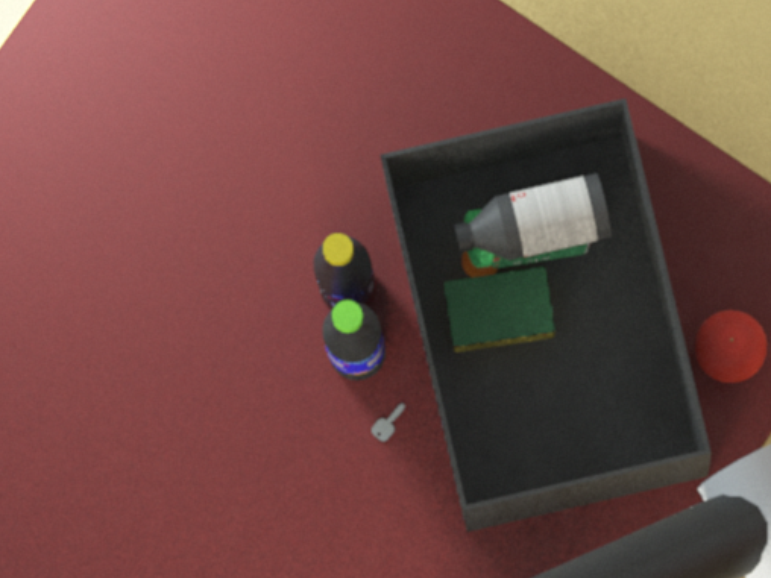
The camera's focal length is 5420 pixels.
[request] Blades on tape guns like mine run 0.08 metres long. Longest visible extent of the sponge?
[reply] about 0.11 metres
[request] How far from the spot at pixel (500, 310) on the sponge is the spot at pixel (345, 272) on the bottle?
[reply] about 0.21 metres
